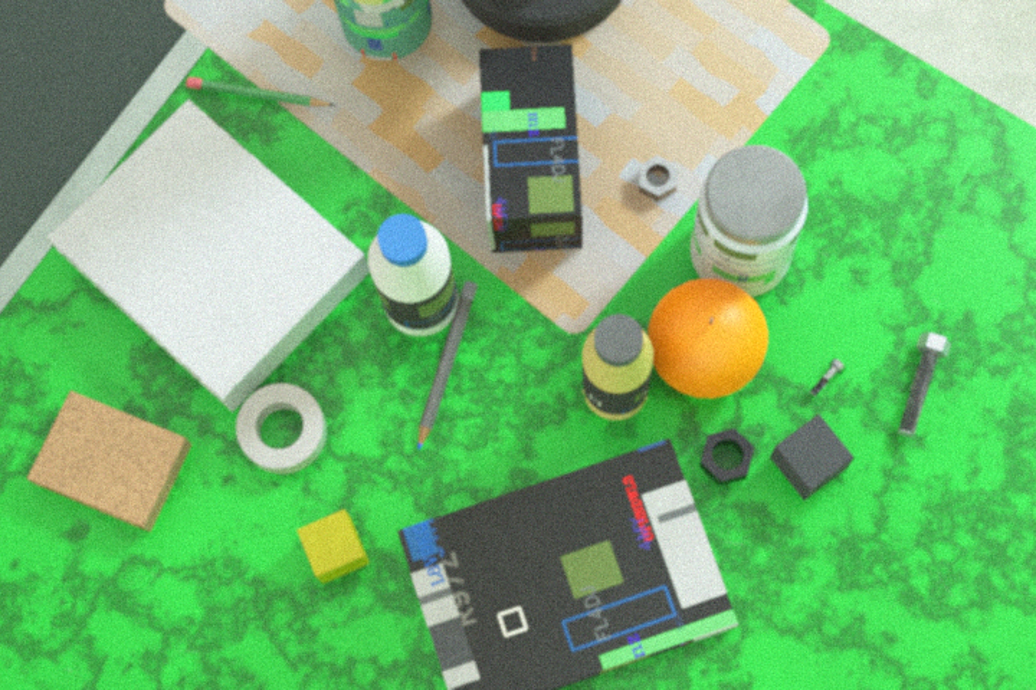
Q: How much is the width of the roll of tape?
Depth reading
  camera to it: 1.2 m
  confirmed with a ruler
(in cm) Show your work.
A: Distance = 120.0 cm (given)
Edge pixels: (250, 397), (313, 460)
Span in the image = √((313 − 250)² + (460 − 397)²) = 89 px
Focal length ≈ 1880 px
True span = distance × span in the image ÷ focal length = 120.0 × 89 ÷ 1880 = 5.7 cm
